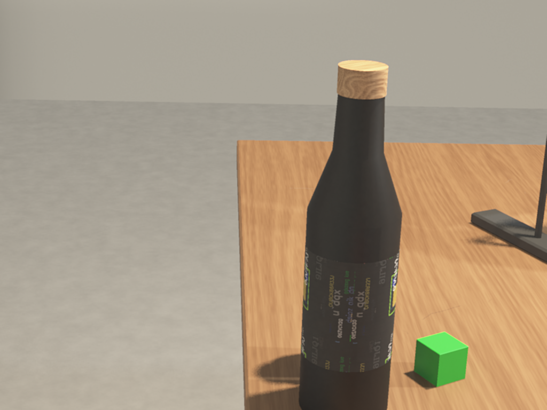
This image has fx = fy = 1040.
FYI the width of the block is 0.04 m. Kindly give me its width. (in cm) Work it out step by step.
Physical size ≈ 4.0 cm, as given
There's nothing to calculate: the width is 4.0 cm.
